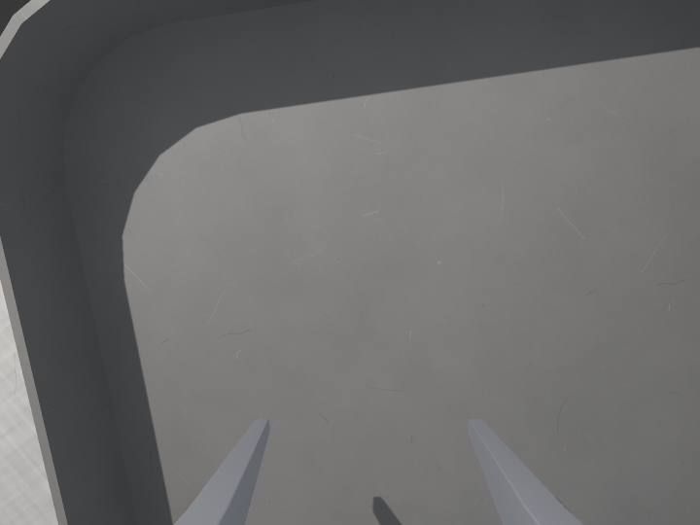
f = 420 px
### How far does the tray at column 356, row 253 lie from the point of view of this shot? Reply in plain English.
Depth: 15.5 centimetres.

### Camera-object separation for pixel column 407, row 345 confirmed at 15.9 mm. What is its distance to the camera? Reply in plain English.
Roughly 15.9 centimetres. The 15.9 mm figure must have the wrong number or unit.

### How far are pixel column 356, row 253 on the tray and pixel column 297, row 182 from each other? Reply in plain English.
That's roughly 3.4 centimetres.

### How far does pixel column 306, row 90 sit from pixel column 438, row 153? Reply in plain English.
~5.2 centimetres

